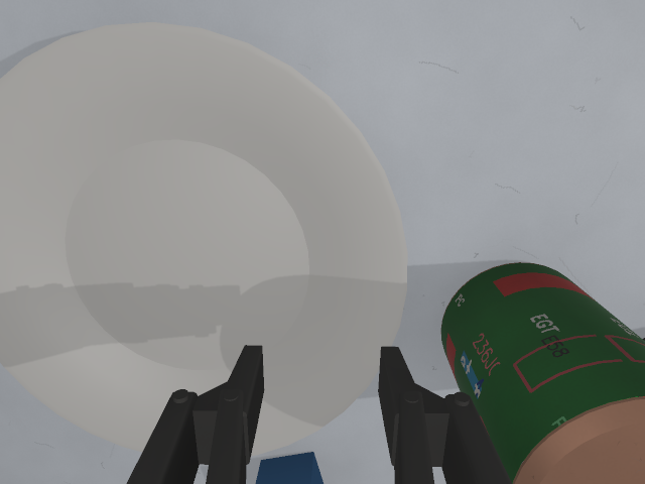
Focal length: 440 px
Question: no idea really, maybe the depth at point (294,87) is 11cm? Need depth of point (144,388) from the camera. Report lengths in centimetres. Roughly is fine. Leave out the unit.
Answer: 24

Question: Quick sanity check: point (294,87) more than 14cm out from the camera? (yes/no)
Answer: yes

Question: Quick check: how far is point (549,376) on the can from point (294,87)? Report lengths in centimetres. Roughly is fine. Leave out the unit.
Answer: 14

